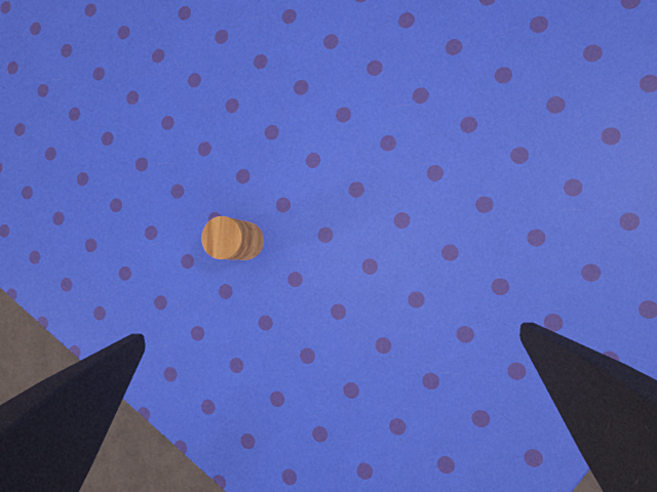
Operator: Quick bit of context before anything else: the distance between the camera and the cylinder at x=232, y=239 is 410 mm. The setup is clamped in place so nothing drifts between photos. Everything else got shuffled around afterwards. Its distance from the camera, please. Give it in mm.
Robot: That's given as 410 mm.
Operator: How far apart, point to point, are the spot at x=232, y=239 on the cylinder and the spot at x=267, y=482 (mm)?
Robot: It comes to 221 mm.
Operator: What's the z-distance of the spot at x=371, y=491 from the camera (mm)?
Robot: That's 424 mm.
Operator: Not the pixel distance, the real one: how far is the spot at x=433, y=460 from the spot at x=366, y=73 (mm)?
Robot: I get 336 mm.
